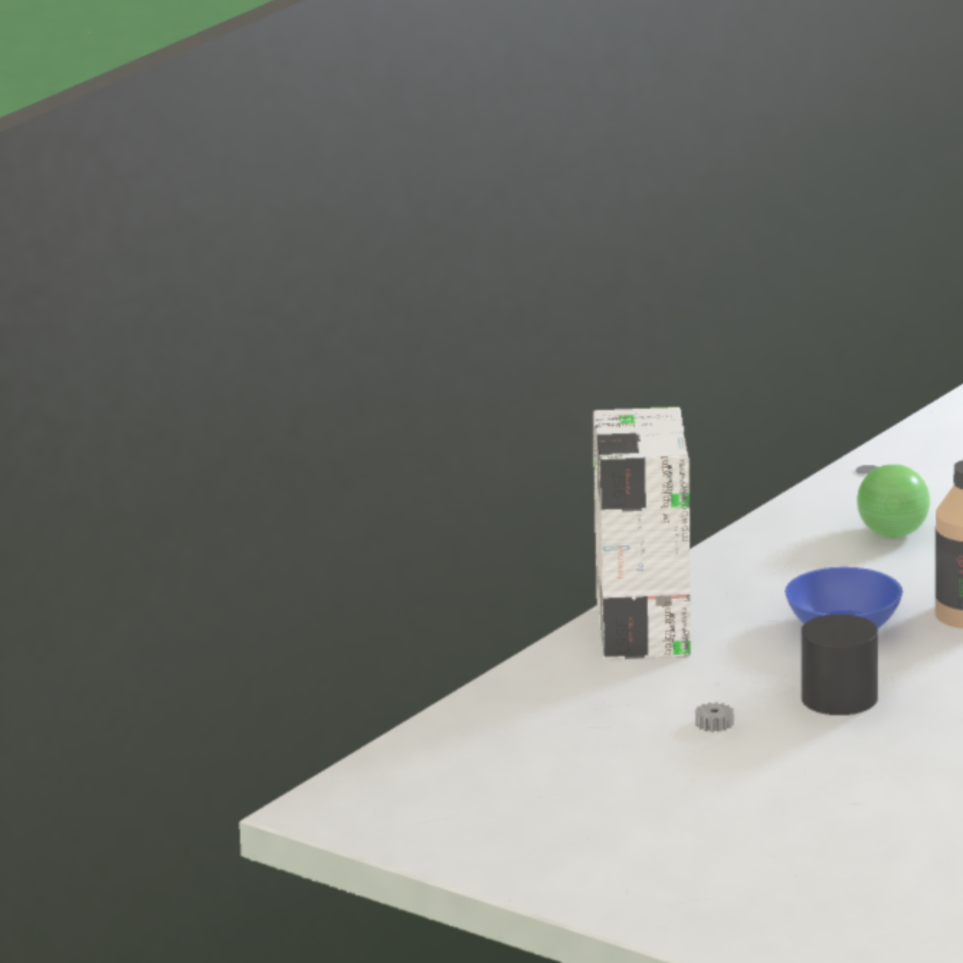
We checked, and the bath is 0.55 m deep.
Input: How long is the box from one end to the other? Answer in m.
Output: 0.18 m.
